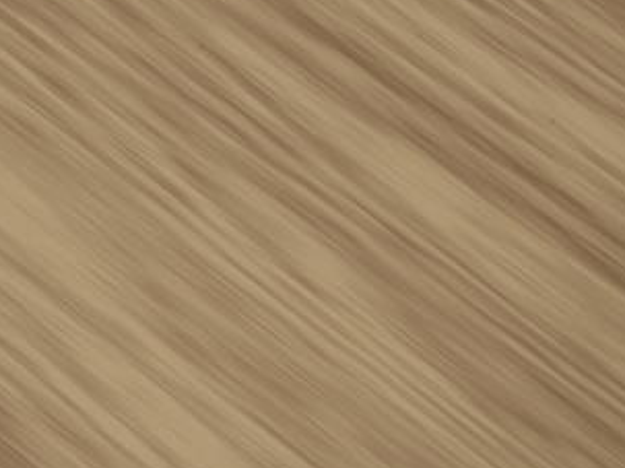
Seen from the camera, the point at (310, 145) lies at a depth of 25 cm.
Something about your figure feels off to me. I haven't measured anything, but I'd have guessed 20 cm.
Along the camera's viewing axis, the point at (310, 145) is 25 cm out.
